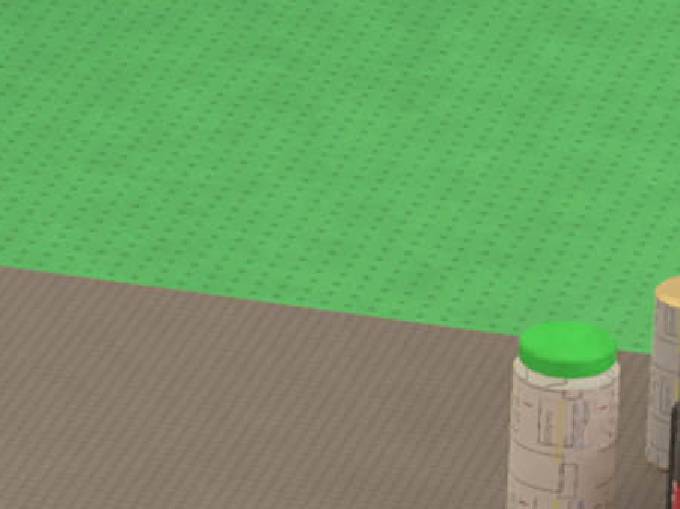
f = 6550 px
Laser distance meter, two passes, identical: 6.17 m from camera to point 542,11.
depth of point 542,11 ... 6.17 m.
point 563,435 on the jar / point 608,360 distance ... 0.05 m.
